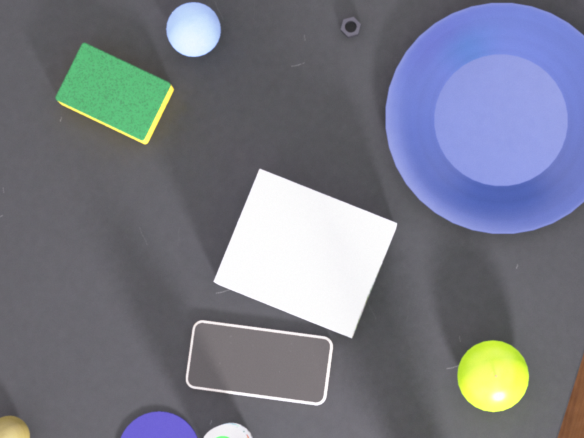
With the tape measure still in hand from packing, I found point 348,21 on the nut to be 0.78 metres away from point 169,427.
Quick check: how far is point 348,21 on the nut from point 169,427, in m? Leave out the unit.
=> 0.78
